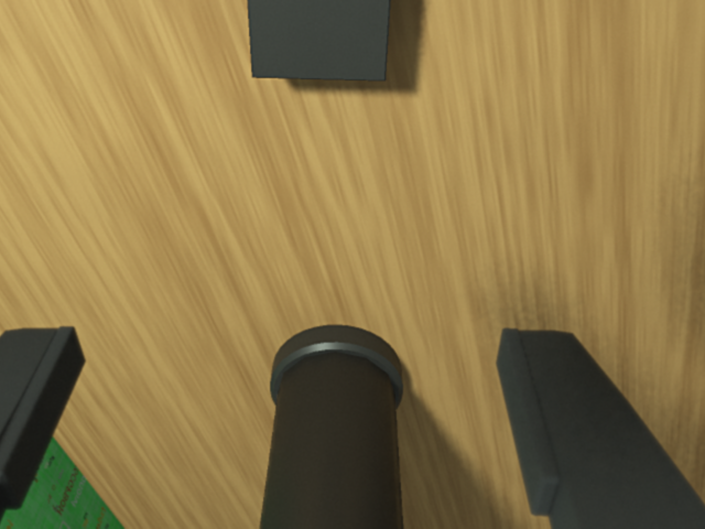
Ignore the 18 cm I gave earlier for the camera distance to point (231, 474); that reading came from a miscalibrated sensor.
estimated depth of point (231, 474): 53.5 cm.
